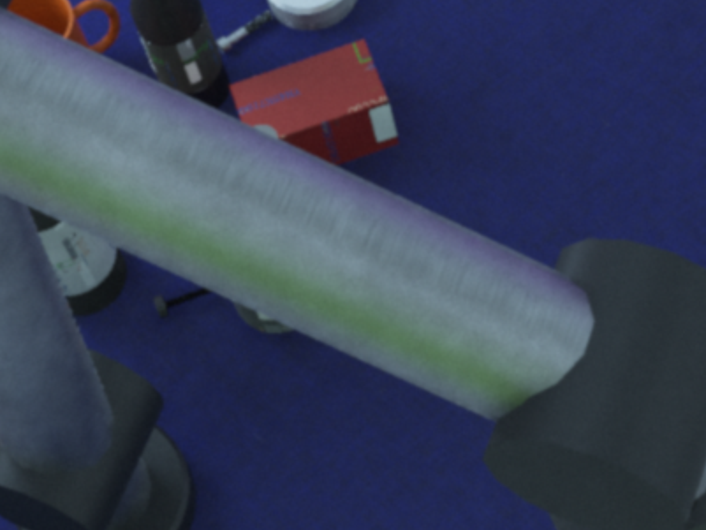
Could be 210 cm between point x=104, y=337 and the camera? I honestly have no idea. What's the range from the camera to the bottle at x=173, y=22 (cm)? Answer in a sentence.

The range from the camera to the bottle at x=173, y=22 is 167 cm.

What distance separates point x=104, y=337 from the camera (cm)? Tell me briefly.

The camera depth at point x=104, y=337 is 170.4 cm.

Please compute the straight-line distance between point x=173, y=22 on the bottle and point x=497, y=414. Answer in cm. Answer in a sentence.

Measured in 3D, the distance from point x=173, y=22 on the bottle to point x=497, y=414 is 74.3 cm.

